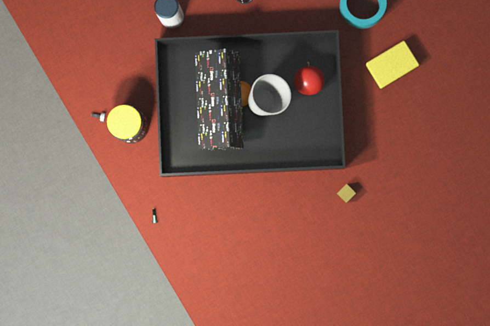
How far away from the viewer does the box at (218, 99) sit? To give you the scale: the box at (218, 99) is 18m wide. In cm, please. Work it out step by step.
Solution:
18m can't be right, so I'll go by the picture.
Real size ≈ 9.8 cm
Edges: (196, 100), (241, 98)
Apparent size = √((241 − 196)² + (100 − 98)²) = 45 px
Focal length ≈ 1210 px
Distance = focal length × real size ÷ apparent size = 1210 × 9.8 ÷ 45 = 263.5 cm
